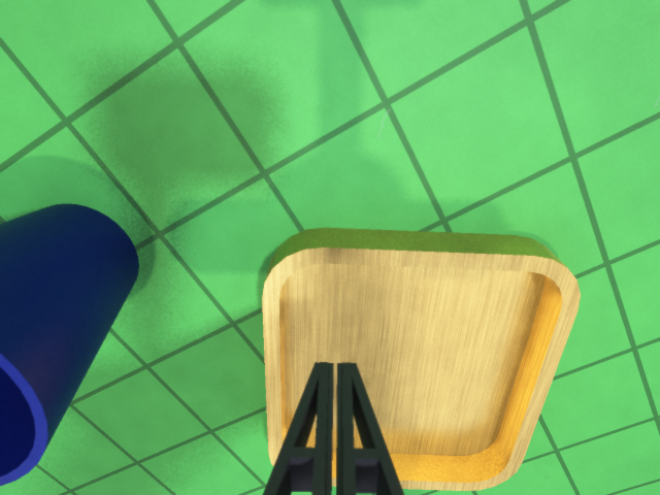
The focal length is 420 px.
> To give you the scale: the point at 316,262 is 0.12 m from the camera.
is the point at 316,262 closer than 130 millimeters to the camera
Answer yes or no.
yes
